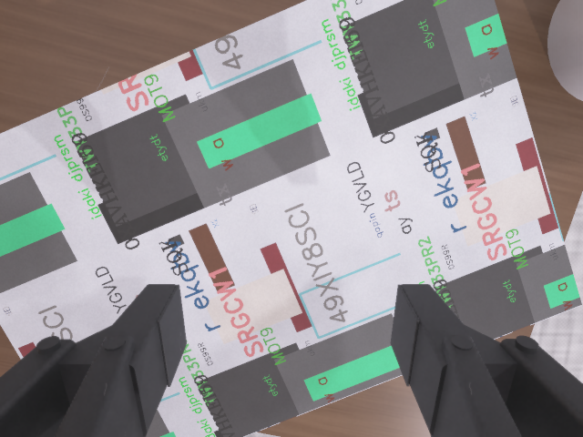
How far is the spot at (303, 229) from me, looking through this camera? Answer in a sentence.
Relative to the camera, the spot at (303, 229) sits at a depth of 152 millimetres.
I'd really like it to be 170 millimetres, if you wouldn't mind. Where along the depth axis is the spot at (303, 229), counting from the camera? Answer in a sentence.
The z-distance from the camera to the spot at (303, 229) is 152 millimetres.
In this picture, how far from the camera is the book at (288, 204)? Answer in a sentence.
The book at (288, 204) sits 150 millimetres from the camera.
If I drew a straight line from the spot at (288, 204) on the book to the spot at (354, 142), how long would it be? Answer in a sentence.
The spot at (288, 204) on the book and the spot at (354, 142) are 37 millimetres apart.
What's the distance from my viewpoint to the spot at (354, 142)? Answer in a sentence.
Along the camera's viewing axis, the spot at (354, 142) is 146 millimetres out.
